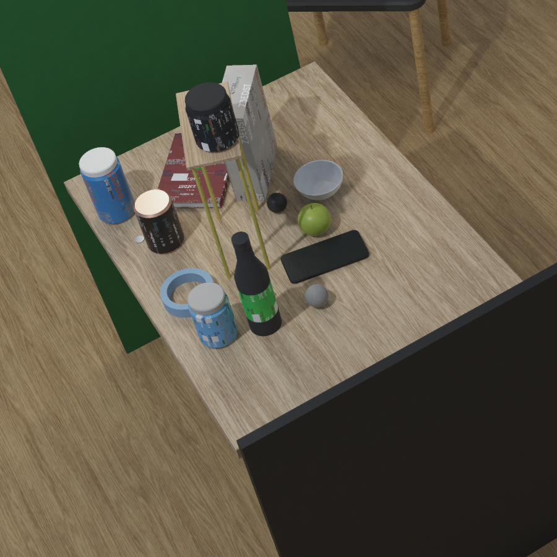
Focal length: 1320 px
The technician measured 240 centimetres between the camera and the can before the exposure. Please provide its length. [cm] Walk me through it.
Depth ≈ 240.0 cm (as stated)
Opposite edges: (147, 191), (170, 252)
Size in the image = √((170 − 147)² + (252 − 191)²) = 65 px
Physical size = depth × size in the image / focal length = 240.0 × 65 / 1320 = 11.8 cm
